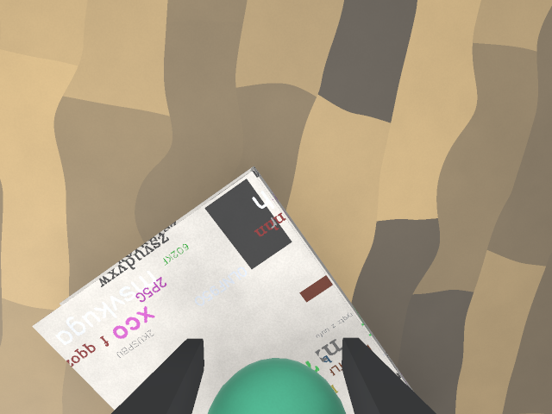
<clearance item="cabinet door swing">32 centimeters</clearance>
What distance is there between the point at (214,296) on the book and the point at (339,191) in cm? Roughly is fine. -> 9 centimeters.
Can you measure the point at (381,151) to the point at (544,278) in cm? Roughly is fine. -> 13 centimeters.
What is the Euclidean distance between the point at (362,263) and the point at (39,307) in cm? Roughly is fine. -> 19 centimeters.
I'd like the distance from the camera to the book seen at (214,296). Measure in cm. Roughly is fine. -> 17 centimeters.
